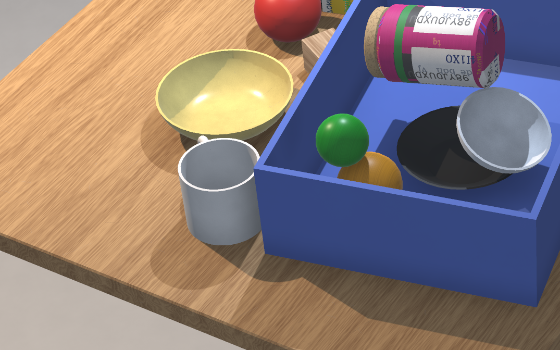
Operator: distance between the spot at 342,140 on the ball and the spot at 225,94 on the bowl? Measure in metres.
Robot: approximately 0.3 metres
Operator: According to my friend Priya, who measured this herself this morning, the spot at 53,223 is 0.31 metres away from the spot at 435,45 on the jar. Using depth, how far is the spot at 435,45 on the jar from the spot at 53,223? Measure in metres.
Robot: 0.31 metres
